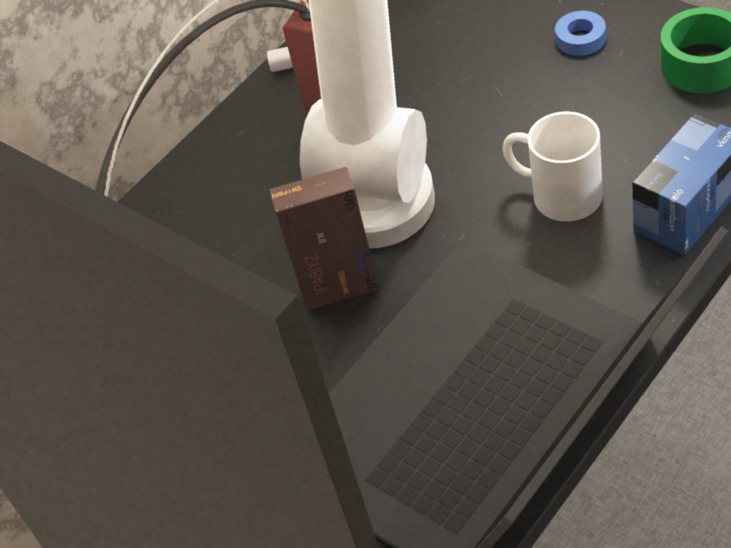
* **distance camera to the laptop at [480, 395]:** 1.42 m
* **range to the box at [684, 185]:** 1.46 m
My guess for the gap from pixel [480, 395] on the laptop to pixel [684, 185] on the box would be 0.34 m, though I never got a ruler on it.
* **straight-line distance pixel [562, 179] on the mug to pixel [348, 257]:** 0.25 m
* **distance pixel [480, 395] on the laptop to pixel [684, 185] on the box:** 0.31 m
